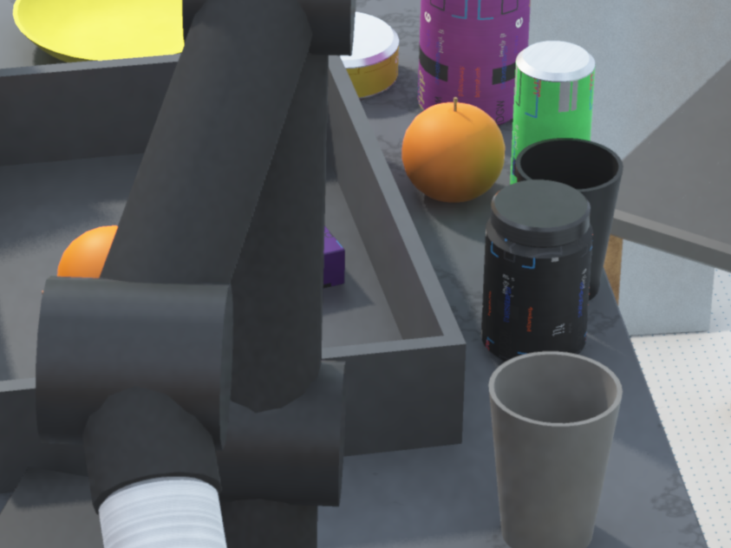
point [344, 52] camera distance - 1.78 metres.
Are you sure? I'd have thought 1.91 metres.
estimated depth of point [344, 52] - 1.78 metres.
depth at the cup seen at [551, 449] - 1.98 metres.
